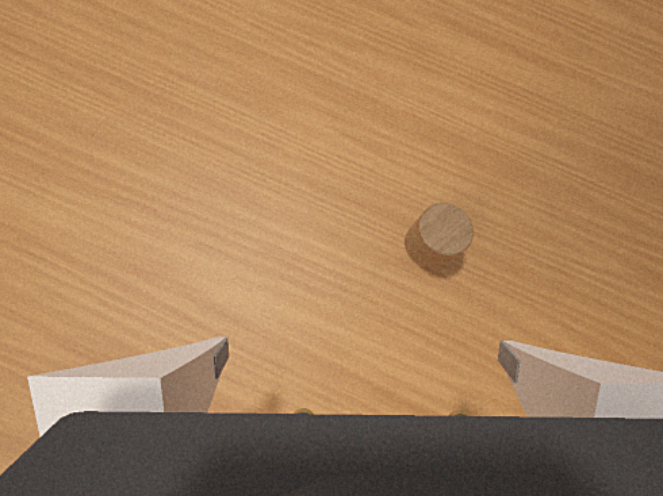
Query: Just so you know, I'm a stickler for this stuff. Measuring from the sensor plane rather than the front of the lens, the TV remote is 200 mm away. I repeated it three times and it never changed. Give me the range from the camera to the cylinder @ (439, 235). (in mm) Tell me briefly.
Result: Approximately 225 mm.
